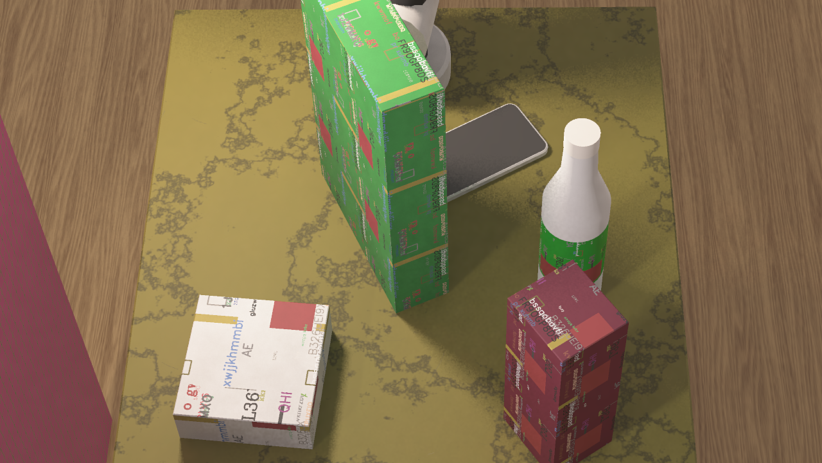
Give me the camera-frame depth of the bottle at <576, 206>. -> About 1.41 meters
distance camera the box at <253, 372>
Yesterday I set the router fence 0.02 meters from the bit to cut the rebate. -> About 1.46 meters
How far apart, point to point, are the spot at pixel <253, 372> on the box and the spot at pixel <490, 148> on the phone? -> About 0.35 meters
